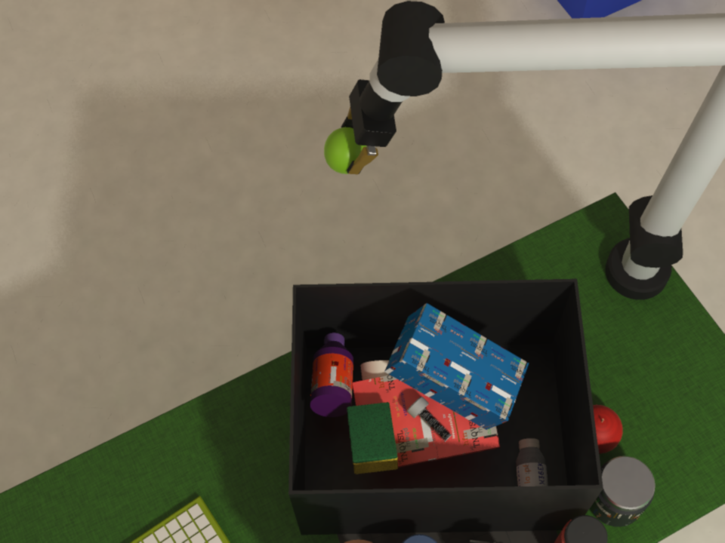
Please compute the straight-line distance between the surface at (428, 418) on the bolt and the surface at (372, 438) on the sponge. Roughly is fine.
0.1 m

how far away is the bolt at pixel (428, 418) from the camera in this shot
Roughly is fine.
1.4 m

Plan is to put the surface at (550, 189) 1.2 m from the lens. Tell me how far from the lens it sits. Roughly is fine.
2.5 m

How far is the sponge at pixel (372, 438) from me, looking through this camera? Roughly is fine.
1.4 m

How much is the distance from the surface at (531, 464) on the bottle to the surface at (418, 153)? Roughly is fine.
1.2 m

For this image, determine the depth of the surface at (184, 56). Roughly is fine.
2.8 m

